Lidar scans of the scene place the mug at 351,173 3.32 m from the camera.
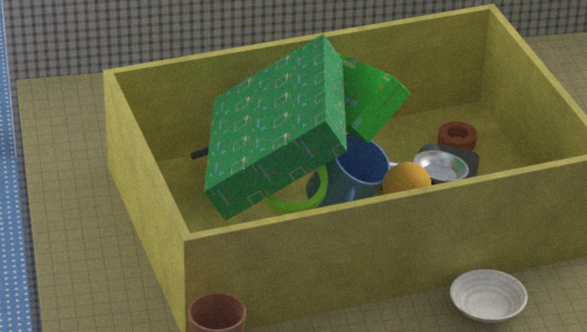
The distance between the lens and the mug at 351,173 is 3.32 m.
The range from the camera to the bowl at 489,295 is 3.17 m.
